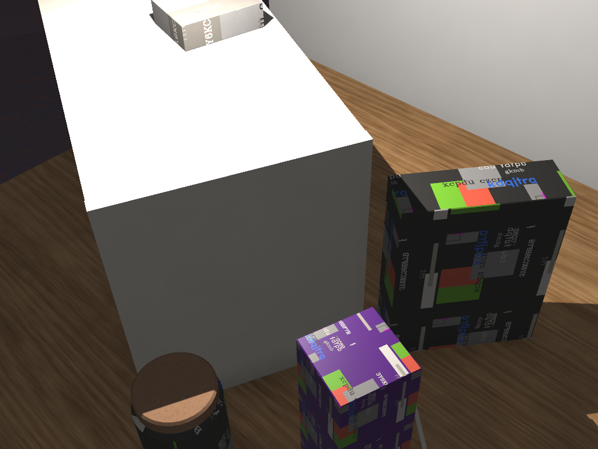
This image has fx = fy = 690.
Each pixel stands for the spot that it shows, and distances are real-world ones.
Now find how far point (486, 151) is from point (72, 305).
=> Roughly 61.7 centimeters in a straight line.
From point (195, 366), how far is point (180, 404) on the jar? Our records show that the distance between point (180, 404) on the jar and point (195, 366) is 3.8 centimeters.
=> From what you told me, 3.8 centimeters.
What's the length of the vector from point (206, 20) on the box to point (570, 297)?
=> I get 52.3 centimeters.
